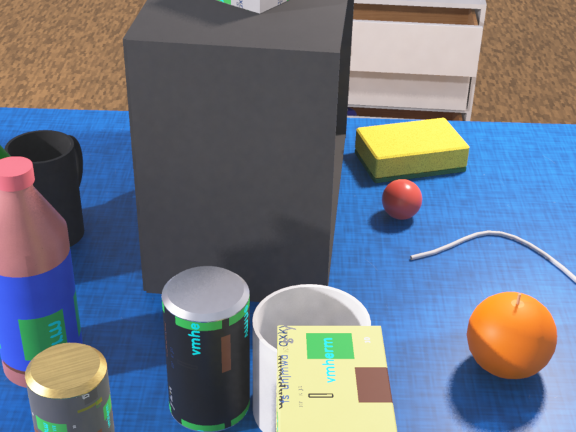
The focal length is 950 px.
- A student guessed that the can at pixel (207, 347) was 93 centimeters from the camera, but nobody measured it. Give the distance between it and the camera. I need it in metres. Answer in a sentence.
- The camera sees the can at pixel (207, 347) at a depth of 0.705 m.
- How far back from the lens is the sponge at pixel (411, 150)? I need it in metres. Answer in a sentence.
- The camera sees the sponge at pixel (411, 150) at a depth of 1.075 m.
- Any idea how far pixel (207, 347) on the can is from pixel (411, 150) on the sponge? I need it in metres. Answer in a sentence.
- Taking depth into account, pixel (207, 347) on the can and pixel (411, 150) on the sponge are 0.454 m apart.
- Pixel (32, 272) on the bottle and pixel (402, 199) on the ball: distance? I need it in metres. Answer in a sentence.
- The distance from pixel (32, 272) on the bottle to pixel (402, 199) on the ball is 0.412 m.
